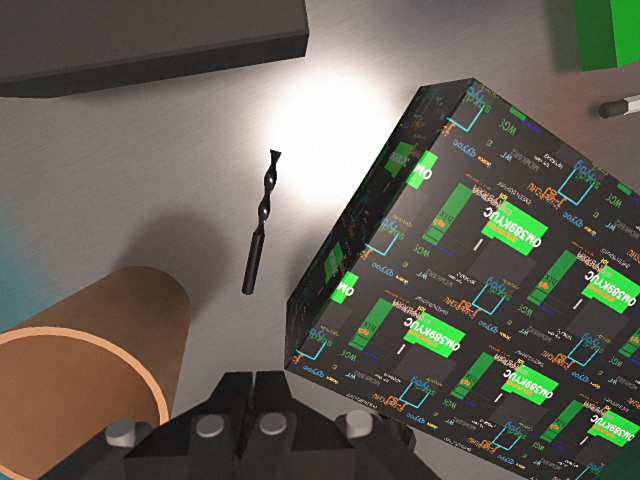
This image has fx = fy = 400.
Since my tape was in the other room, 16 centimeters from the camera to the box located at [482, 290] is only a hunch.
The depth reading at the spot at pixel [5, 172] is 18.9 centimeters.
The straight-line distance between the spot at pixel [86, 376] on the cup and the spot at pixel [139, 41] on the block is 15.6 centimeters.
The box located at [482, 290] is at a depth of 15.6 centimeters.
